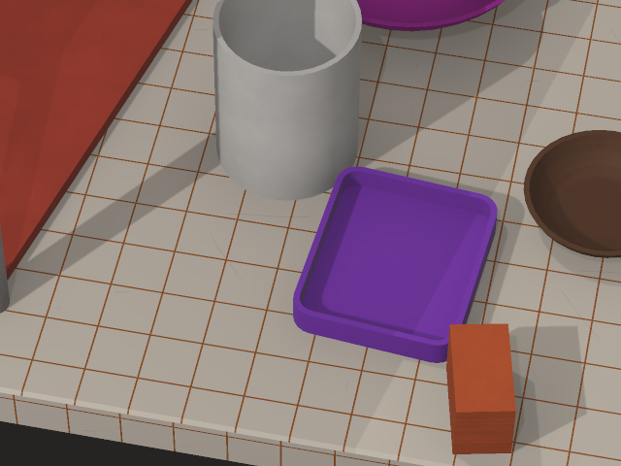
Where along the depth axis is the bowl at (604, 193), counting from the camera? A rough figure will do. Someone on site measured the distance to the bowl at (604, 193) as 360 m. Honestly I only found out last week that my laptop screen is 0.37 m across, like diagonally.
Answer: It looks closer to 1.5 m, so I'd double-check that 360 m.
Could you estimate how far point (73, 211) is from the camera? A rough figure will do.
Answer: 1.5 m
